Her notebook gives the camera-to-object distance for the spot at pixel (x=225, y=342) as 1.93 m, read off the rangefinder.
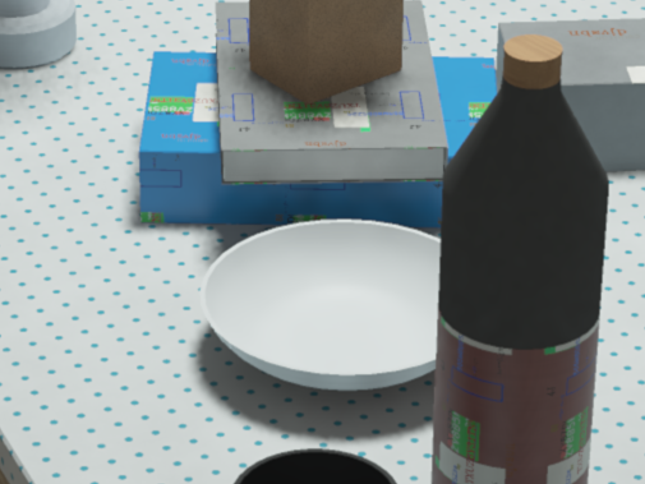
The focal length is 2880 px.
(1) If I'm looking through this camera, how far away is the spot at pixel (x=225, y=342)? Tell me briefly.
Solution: 1.93 m.
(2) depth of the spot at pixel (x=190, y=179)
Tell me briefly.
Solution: 2.11 m.
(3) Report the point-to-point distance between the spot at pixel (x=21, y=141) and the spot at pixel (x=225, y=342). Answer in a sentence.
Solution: It comes to 0.38 m.
